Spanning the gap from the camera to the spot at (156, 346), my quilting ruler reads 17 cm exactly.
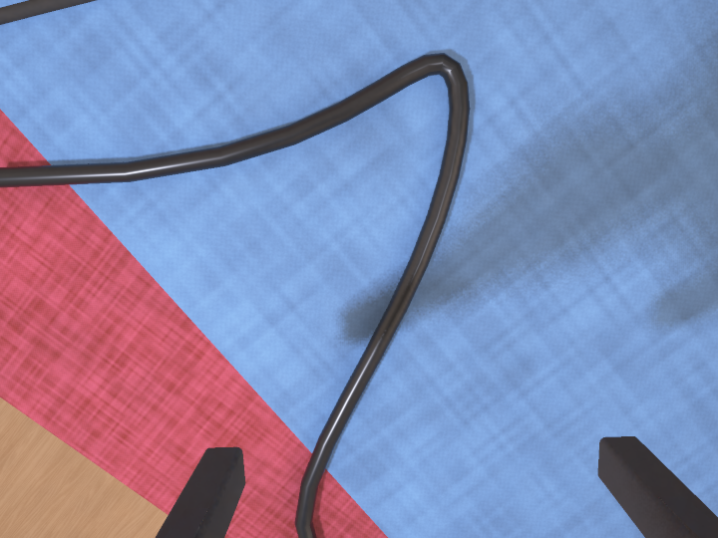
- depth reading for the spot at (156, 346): 17 cm
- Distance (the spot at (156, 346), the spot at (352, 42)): 12 cm
